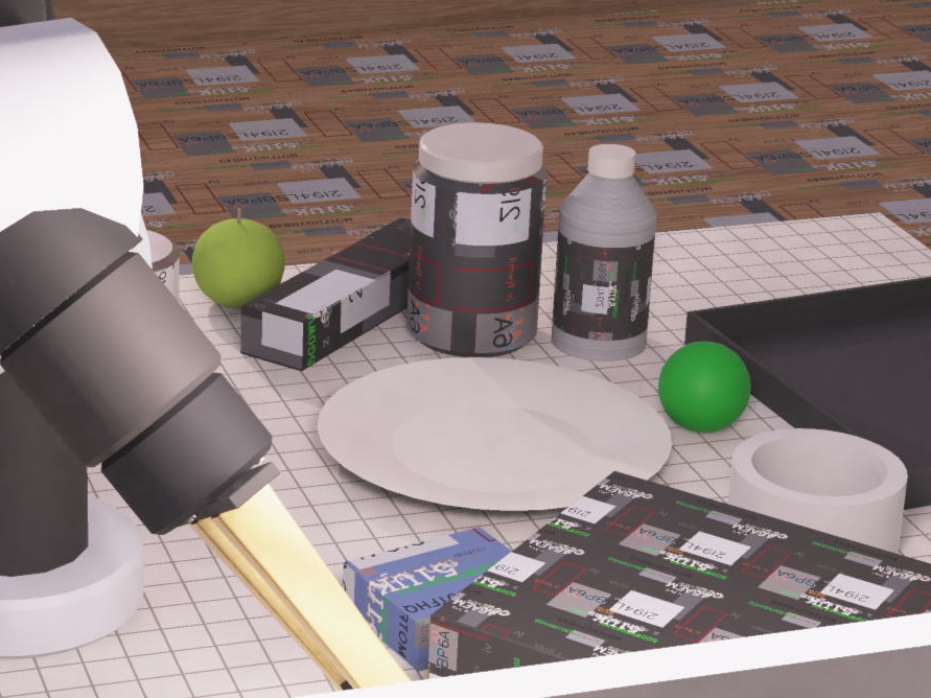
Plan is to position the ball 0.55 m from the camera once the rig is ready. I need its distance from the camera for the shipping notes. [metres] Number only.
1.62

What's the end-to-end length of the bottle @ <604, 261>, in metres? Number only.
0.14

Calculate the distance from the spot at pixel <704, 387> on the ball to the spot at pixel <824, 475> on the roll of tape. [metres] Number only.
0.11

